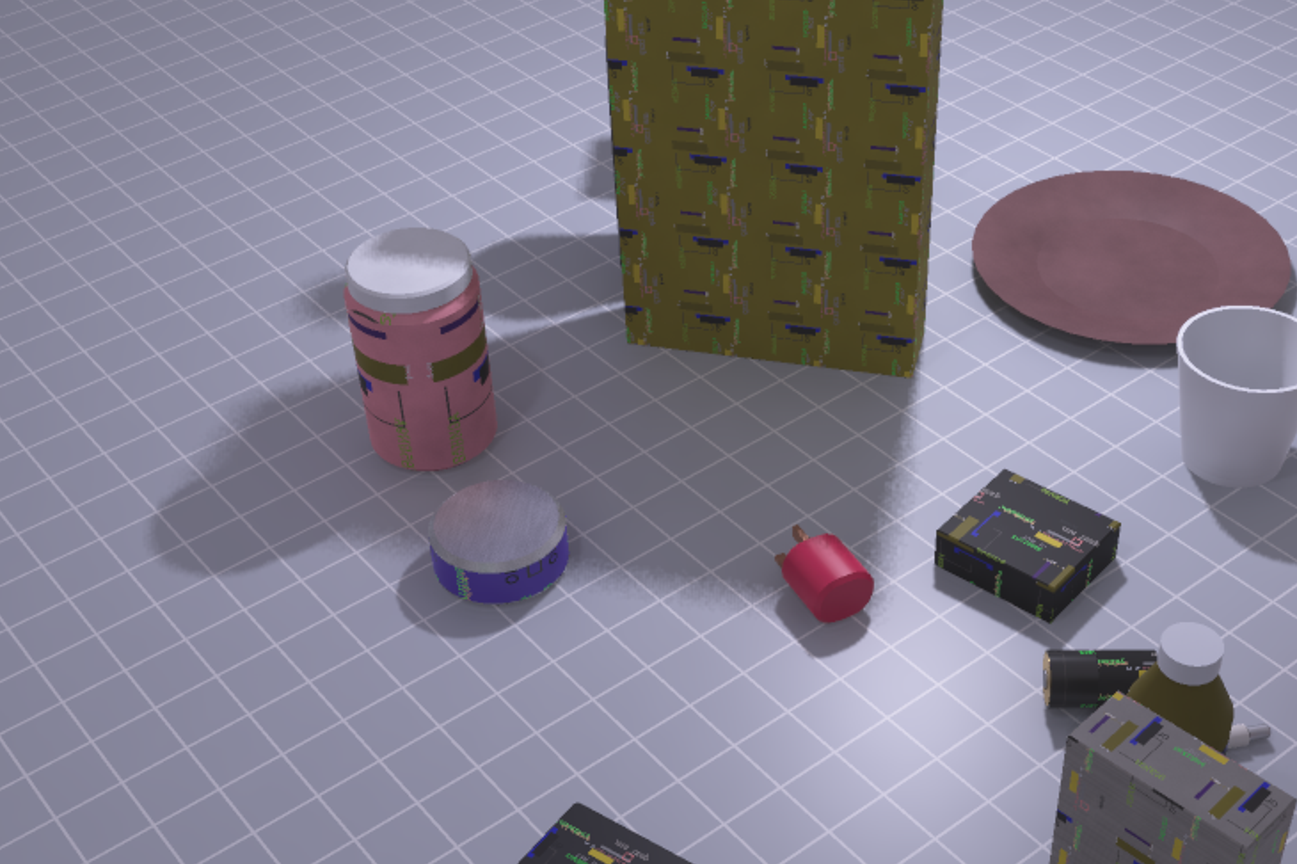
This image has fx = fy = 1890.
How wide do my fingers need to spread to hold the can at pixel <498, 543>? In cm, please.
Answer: 8.3 cm
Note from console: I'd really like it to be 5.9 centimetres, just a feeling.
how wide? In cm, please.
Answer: 8.3 cm
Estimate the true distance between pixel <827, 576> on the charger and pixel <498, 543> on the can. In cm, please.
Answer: 20 cm
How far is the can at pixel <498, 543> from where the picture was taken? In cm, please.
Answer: 114.6 cm
